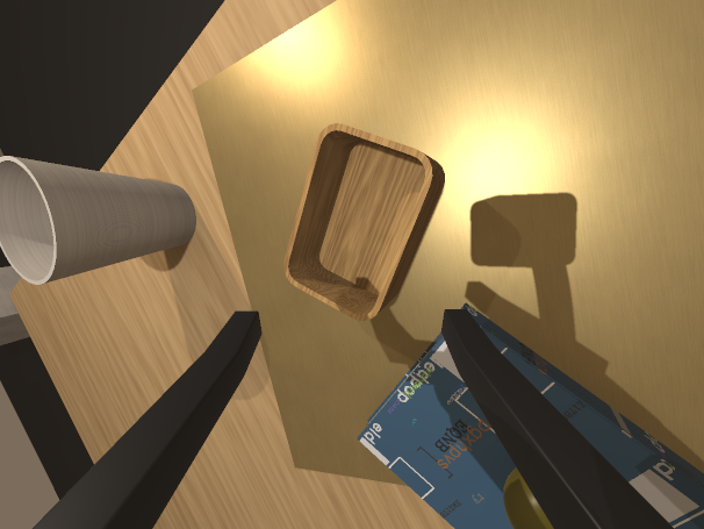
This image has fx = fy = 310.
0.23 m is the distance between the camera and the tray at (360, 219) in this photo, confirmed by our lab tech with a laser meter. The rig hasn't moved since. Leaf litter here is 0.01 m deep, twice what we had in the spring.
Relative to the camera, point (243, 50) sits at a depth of 0.25 m.
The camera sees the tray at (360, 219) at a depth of 0.23 m.
